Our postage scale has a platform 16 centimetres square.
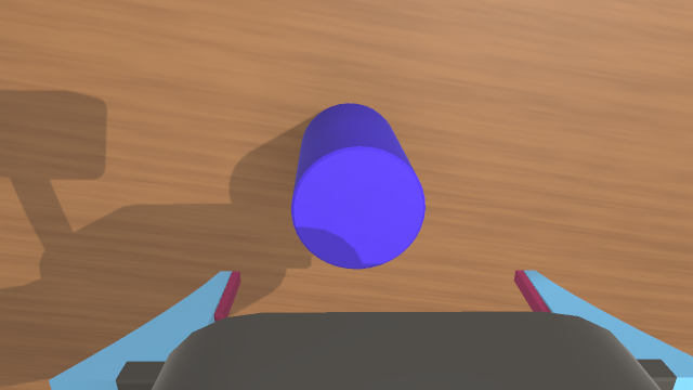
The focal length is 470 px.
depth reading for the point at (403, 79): 23.1 centimetres
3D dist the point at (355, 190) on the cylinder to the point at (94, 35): 14.8 centimetres
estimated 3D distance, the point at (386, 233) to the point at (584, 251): 15.8 centimetres
